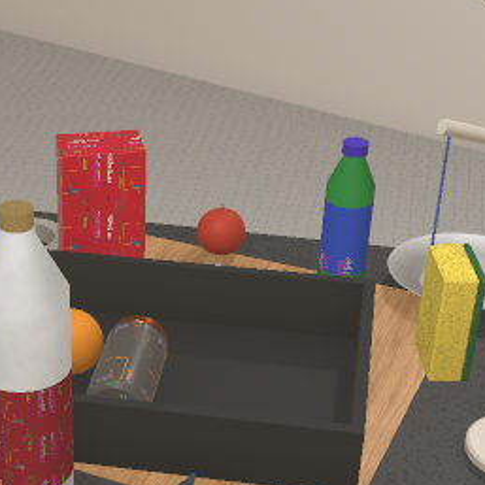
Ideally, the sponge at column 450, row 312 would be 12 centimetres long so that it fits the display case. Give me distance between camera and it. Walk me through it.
True span: about 11.8 cm
Opposite edges: (439, 380), (461, 243)
Span in the image = sqrt((461 - 439)^2 + (380 - 243)^2) = 139 px
Focal length: about 1310 px
Depth = focal length * true span / span in the image = 1310 * 11.8 / 139 = 111.2 cm
